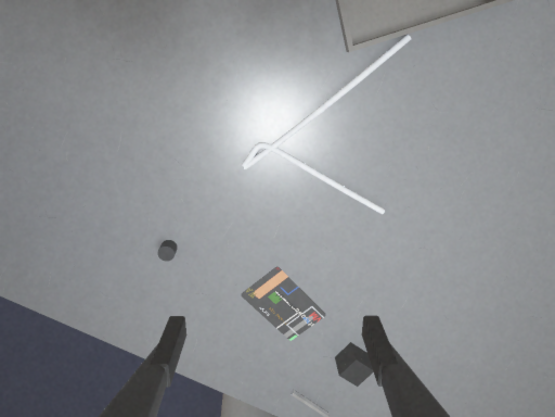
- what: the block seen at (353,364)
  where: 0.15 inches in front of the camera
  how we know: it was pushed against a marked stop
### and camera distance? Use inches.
That 0.15 inches doesn't fit this picture. I'd estimate 17.4 inches.

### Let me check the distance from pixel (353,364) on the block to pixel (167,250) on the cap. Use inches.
~9.4 inches.

